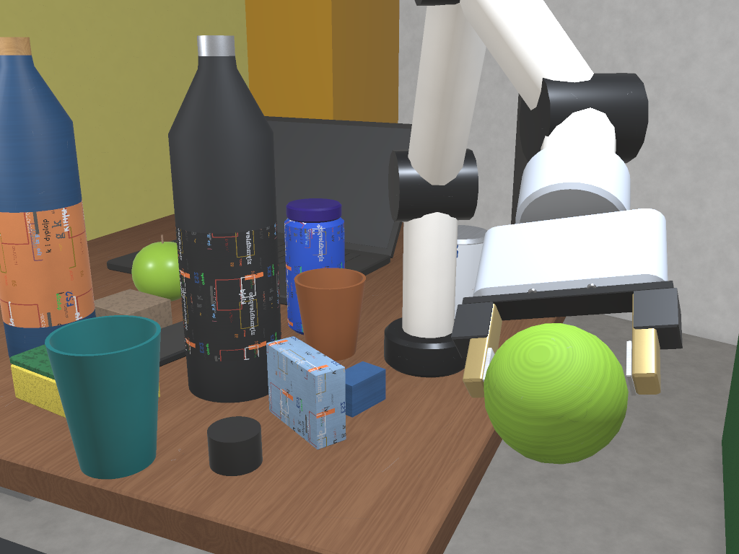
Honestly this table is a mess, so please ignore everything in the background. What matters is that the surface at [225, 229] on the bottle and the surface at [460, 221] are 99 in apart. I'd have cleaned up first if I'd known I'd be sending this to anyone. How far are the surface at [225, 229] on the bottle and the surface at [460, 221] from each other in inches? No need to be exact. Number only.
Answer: 99
